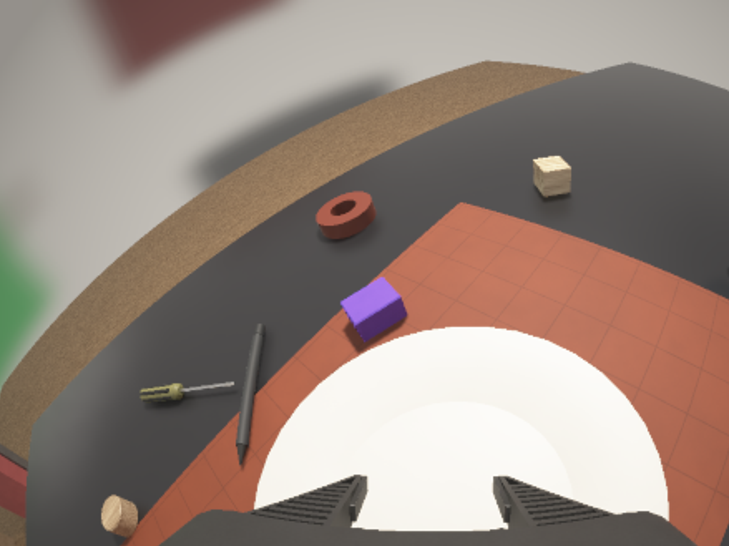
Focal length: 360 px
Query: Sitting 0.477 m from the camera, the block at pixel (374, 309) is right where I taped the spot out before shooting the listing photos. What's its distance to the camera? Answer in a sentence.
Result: The z-distance from the camera to the block at pixel (374, 309) is 0.477 m.
